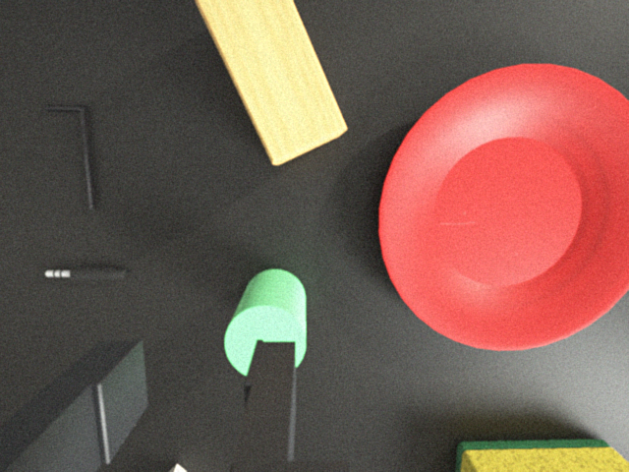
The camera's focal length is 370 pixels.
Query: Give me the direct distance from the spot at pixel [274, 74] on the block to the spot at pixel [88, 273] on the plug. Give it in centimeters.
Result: approximately 14.5 cm
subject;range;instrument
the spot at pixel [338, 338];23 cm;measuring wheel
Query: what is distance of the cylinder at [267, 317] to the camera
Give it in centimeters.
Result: approximately 16.4 cm
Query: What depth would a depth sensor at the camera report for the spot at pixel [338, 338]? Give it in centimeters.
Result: 23 cm
